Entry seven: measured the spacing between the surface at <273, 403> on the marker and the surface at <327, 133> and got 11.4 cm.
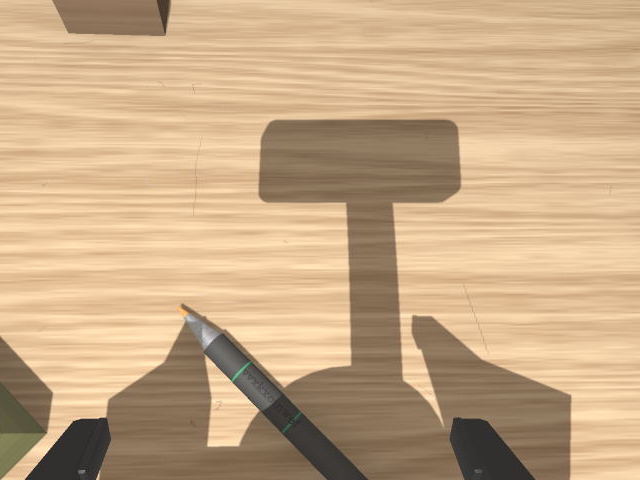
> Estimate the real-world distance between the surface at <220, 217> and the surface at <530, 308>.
Roughly 12.6 cm.
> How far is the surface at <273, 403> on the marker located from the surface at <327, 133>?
11.4 cm.
